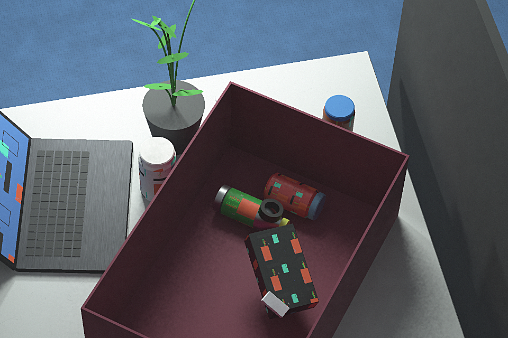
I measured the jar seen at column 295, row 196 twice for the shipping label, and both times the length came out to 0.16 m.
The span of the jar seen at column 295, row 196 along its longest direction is 0.16 m.
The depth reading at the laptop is 4.01 m.
